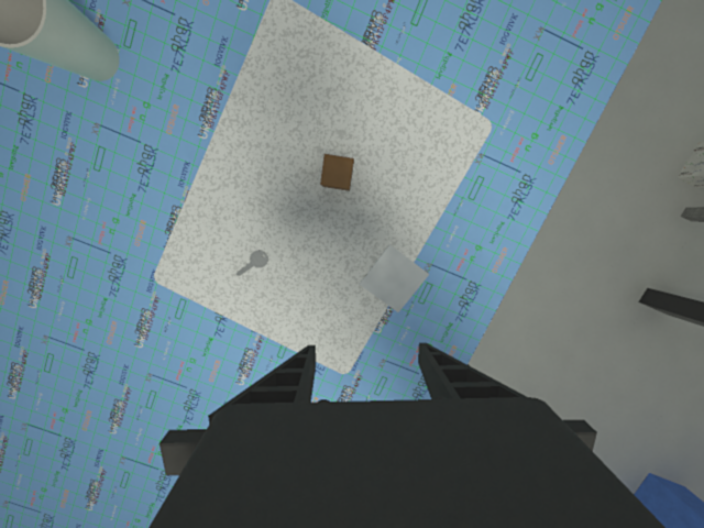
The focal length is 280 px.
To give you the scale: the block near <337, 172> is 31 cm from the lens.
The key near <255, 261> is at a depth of 35.8 cm.
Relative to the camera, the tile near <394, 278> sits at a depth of 36.2 cm.
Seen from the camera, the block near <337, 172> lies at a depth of 31 cm.
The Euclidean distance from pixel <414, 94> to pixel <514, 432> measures 35.5 cm.
